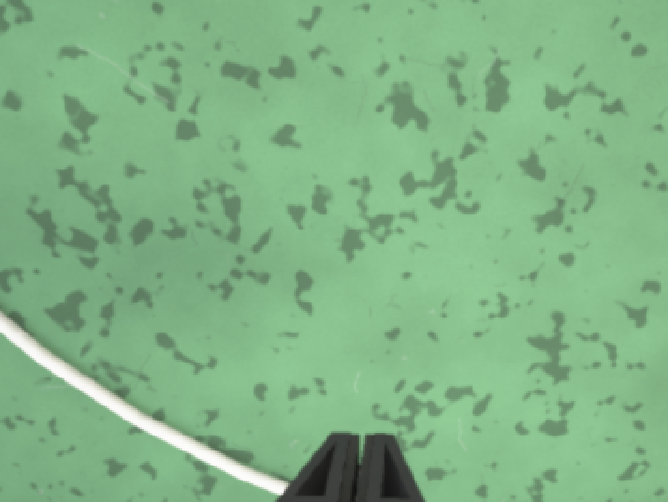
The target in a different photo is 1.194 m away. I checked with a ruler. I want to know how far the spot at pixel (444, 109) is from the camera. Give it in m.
0.191 m
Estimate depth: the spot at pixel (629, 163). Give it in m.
0.192 m
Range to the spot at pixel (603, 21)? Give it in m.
0.178 m
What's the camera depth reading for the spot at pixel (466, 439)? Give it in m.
0.233 m
